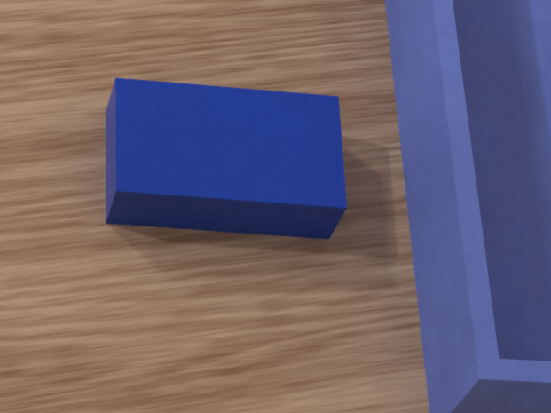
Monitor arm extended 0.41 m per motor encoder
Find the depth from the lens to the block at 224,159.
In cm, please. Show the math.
True span ≈ 4.7 cm
Opposite edges: (221, 231), (231, 87)
Span in pixels = √((231 - 221)² + (231 - 87)²) = 144 px
Focal length ≈ 1760 px
Distance from the camera = focal length · true span / span in pixels = 1760 · 4.7 / 144 = 57.4 cm
